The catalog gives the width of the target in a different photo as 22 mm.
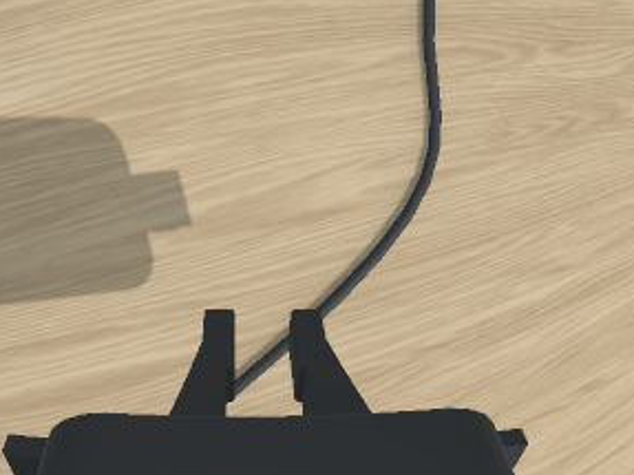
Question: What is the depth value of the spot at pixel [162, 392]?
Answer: 219 mm

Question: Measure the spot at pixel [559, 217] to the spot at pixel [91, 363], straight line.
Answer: 249 mm

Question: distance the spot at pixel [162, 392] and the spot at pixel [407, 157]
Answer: 150 mm

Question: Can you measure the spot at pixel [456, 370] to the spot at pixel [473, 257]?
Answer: 59 mm

